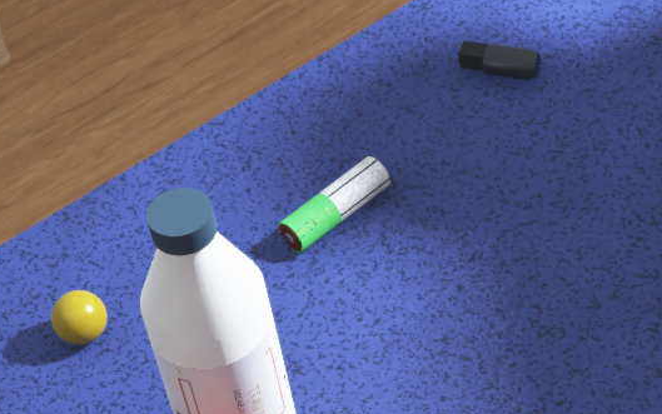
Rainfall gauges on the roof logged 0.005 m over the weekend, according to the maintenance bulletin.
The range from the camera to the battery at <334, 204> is 1.085 m.
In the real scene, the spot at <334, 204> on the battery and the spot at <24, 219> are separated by 1.276 m, point to point.
